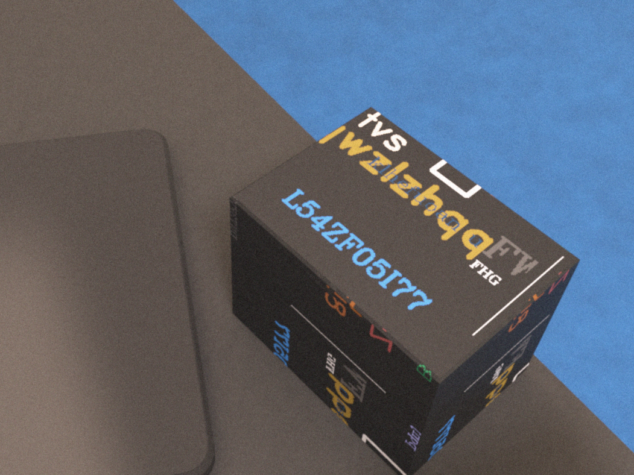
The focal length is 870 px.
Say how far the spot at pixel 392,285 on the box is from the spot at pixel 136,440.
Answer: approx 3.5 inches
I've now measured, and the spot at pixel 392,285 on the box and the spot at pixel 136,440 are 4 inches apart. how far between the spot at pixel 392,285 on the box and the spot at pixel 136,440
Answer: 4 inches
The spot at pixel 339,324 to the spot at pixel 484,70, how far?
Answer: Straight line: 62.4 inches.
